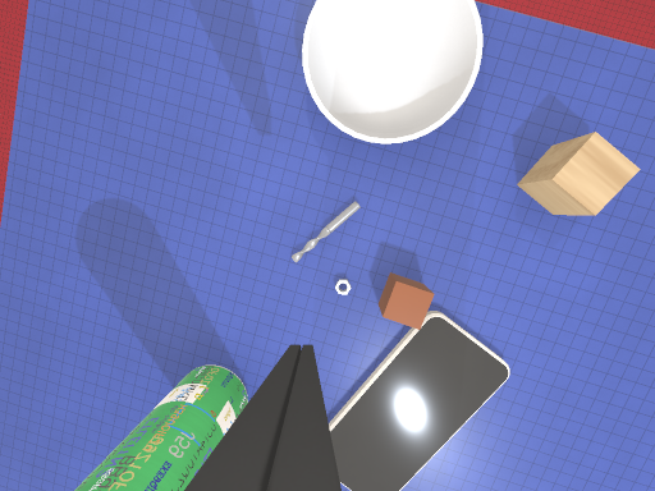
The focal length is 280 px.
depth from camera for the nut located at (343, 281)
~0.191 meters
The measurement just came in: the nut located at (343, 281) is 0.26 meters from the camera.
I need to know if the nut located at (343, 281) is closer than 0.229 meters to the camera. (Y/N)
N
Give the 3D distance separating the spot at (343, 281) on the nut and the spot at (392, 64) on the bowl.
~0.194 meters
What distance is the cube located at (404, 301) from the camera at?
~0.232 meters
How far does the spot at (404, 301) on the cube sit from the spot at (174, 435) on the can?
~0.198 meters
